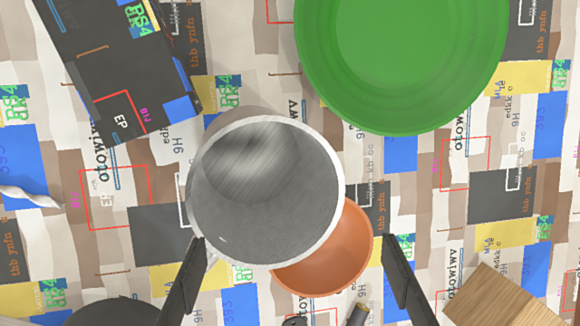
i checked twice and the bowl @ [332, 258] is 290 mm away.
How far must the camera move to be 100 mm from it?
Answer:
190 mm.
